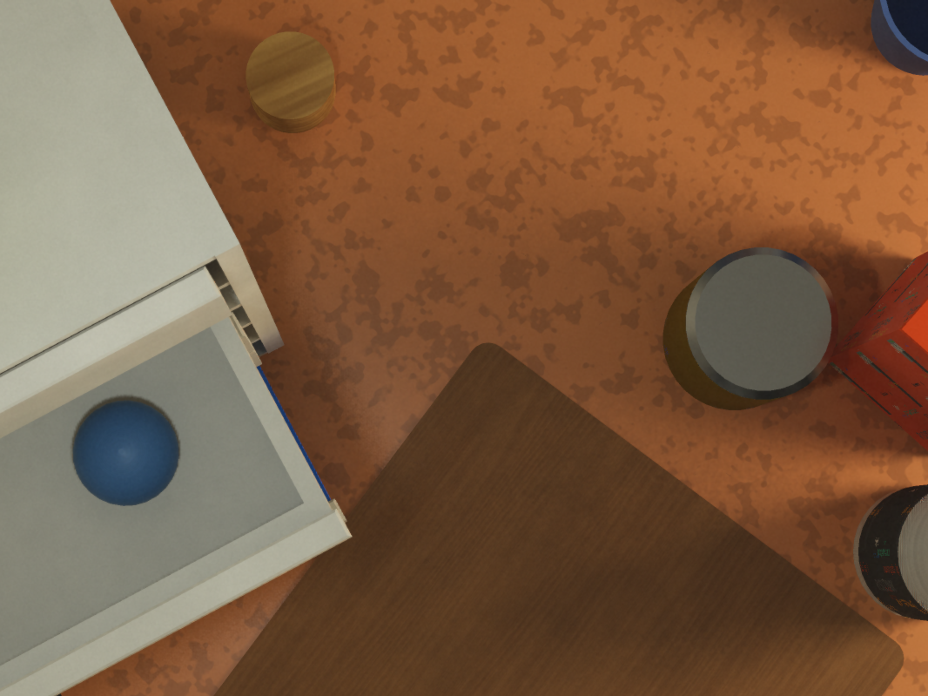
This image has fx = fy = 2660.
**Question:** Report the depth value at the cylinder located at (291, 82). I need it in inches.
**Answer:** 53.4 inches

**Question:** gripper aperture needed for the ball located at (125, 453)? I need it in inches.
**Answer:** 1.7 inches

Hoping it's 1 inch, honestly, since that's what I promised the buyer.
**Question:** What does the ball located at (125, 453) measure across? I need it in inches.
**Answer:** 1.7 inches

